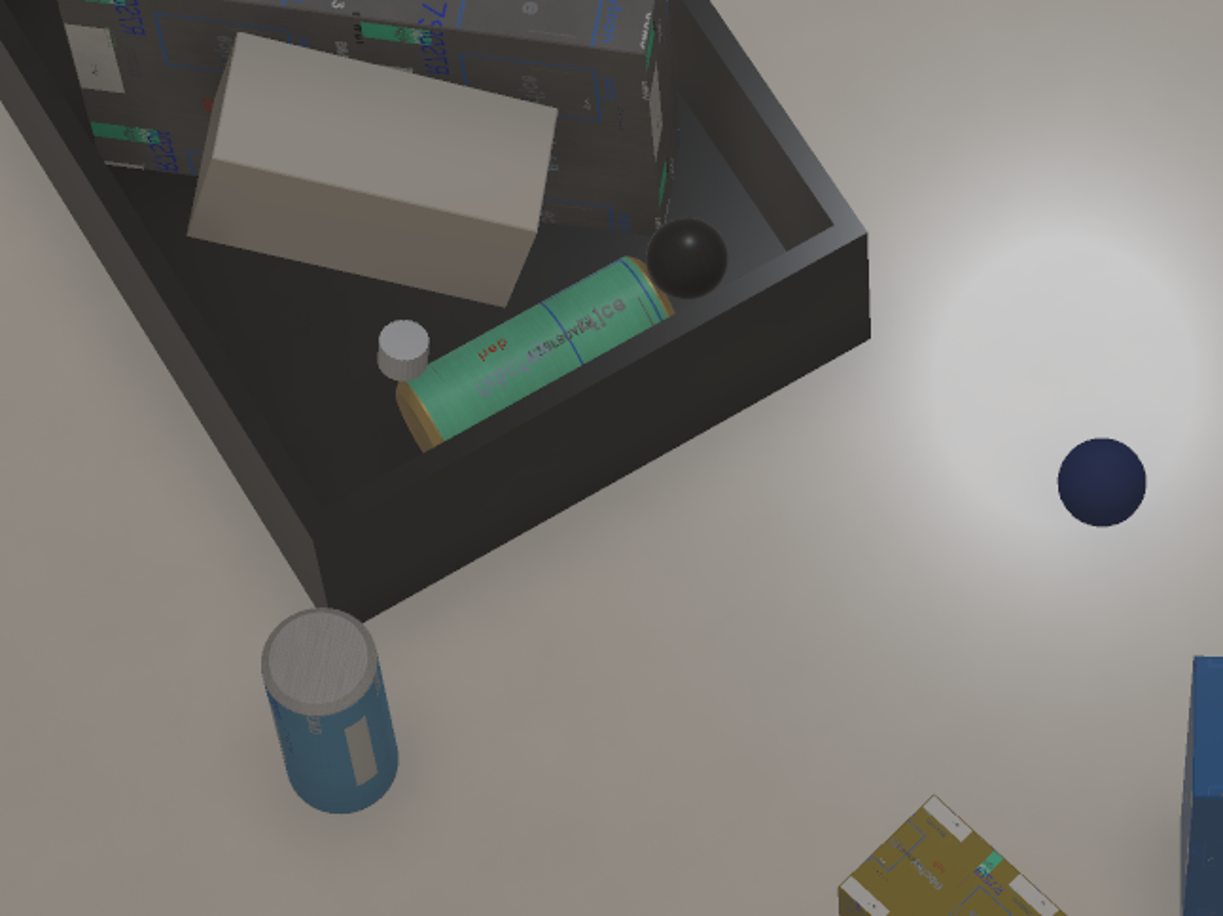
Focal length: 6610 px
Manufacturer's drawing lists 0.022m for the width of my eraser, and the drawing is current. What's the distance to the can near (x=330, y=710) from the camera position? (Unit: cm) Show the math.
Physical size ≈ 5.2 cm
Edge pixels: (274, 725), (384, 697)
Apparent size = sqrt((384 - 274)^2 + (725 - 697)^2) = 114 px
Depth = focal length * physical size / apparent size = 6610 * 5.2 / 114 = 301.5 cm
